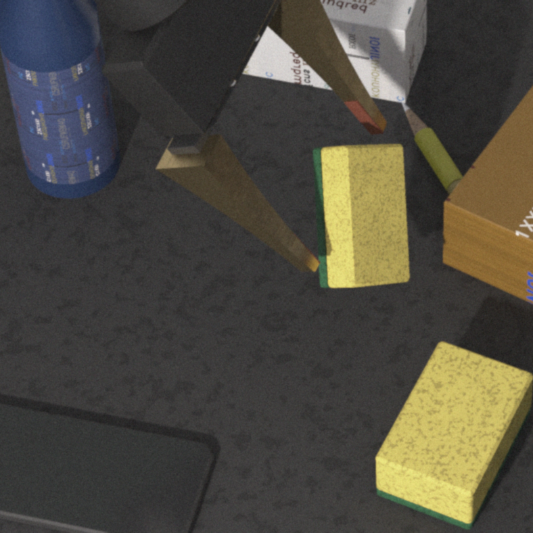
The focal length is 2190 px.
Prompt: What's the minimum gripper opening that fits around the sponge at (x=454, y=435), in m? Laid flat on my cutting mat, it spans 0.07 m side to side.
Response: 0.07 m

